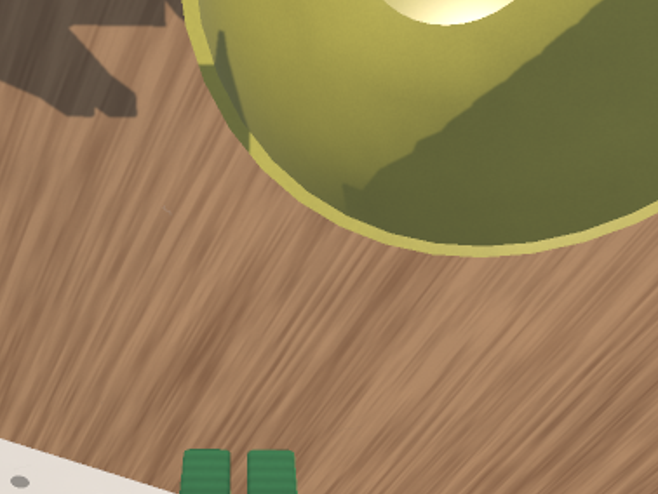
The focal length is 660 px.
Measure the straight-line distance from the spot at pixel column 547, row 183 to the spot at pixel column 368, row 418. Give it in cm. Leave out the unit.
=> 12.9
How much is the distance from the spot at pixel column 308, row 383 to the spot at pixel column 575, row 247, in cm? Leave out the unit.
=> 10.2
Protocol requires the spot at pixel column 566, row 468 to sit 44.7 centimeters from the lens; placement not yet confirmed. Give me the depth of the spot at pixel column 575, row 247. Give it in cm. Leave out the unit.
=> 22.4
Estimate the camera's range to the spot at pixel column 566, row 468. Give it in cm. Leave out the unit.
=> 28.5
